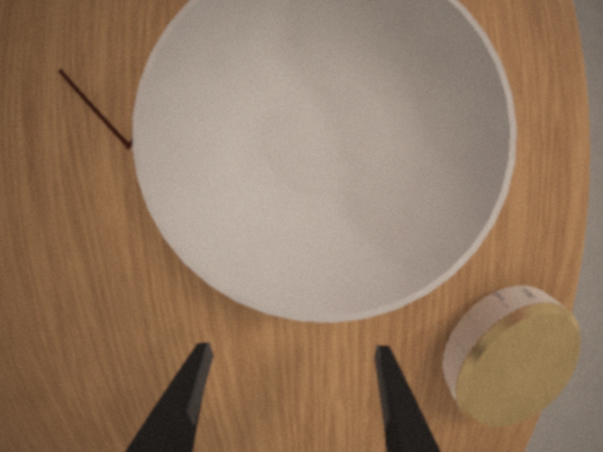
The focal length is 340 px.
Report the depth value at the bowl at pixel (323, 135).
15.9cm

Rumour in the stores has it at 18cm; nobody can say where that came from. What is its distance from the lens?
15.9cm

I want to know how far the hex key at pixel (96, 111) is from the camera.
16.6cm

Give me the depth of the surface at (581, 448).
127.4cm

